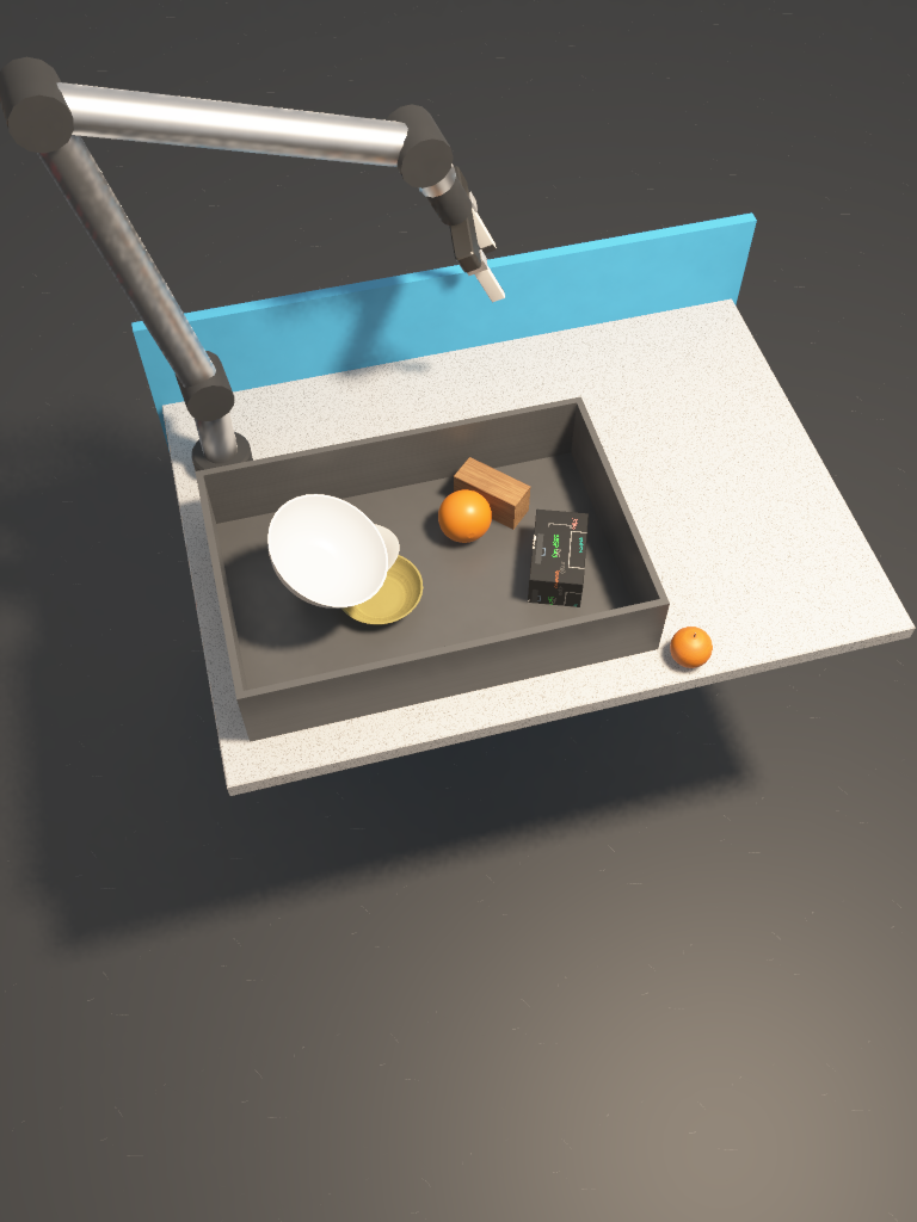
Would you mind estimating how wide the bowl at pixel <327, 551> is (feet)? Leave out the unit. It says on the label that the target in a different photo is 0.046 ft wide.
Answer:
0.5
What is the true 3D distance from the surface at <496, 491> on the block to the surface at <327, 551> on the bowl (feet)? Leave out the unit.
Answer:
0.9
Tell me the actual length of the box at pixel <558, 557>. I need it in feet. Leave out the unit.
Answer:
0.5
